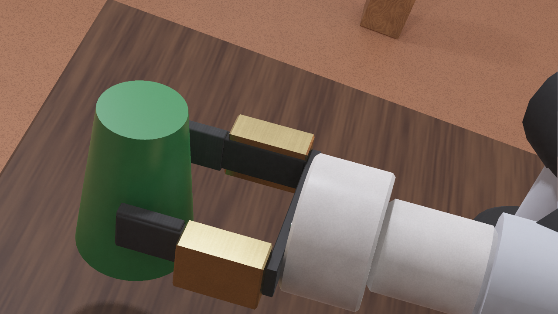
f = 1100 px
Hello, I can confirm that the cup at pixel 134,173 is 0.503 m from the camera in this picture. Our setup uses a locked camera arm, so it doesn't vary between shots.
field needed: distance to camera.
The depth is 0.503 m.
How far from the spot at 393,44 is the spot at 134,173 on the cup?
1.568 m
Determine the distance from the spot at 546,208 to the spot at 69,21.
Straight line: 1.251 m.
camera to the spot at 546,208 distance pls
That's 0.654 m.
